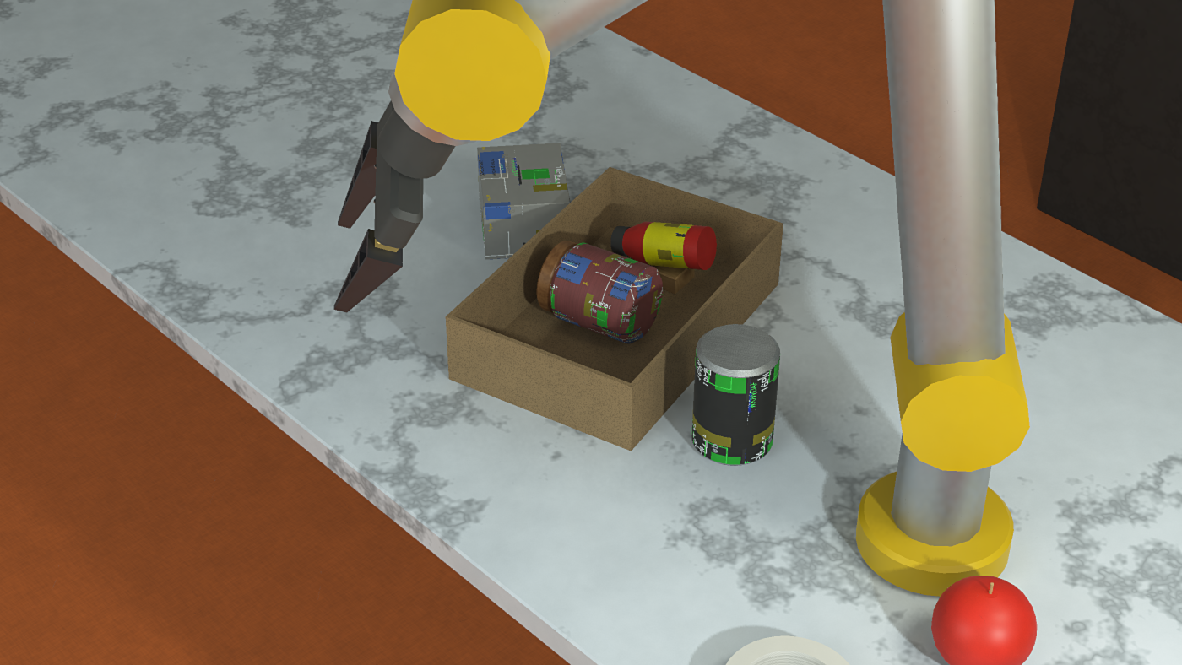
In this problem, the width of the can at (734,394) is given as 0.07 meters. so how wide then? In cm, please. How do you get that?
Real span ≈ 7.0 cm (your figure)
There's nothing to calculate: the width is 7.0 cm.
